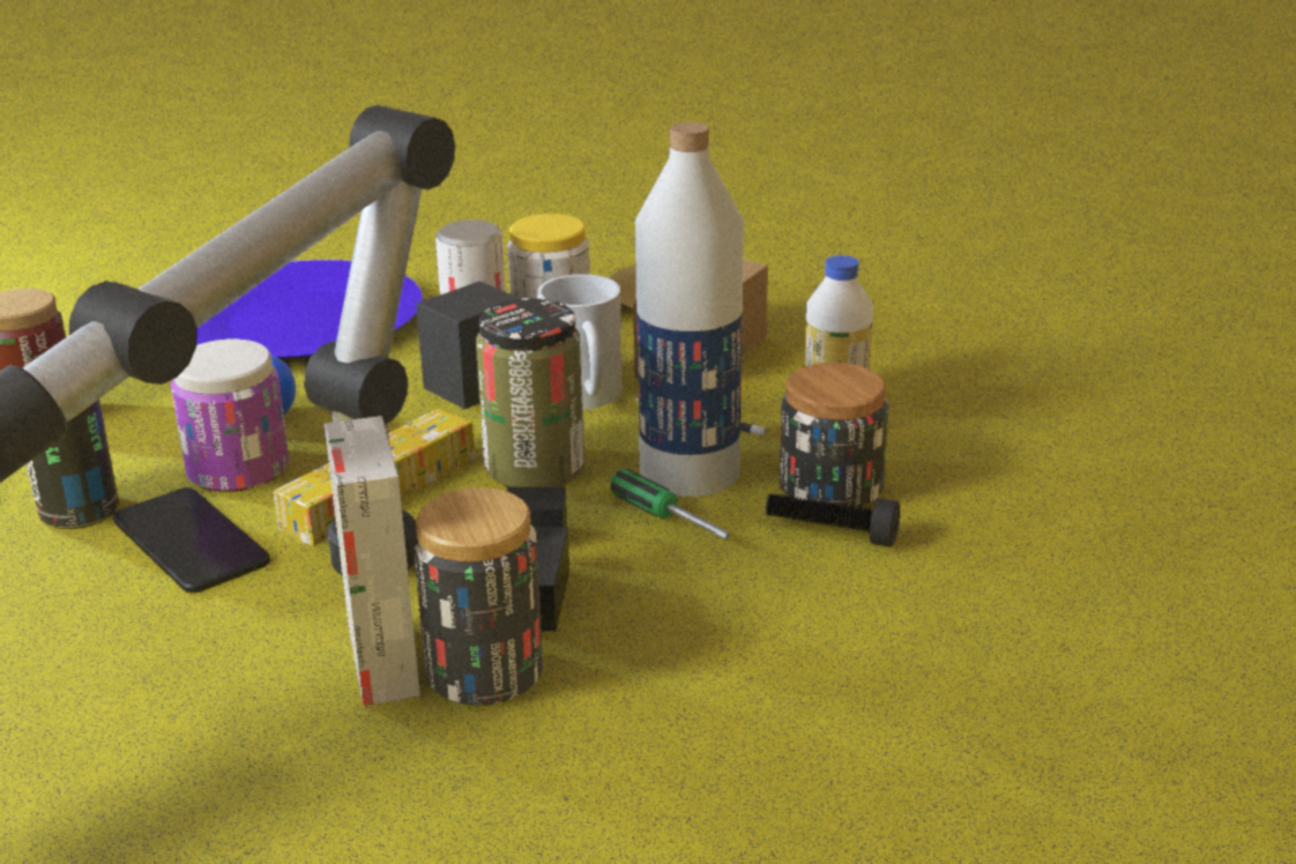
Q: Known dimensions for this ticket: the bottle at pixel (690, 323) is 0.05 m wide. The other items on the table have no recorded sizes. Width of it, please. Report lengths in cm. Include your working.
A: True size ≈ 5.0 cm (your figure)
There's nothing to calculate: the width is 5.0 cm.
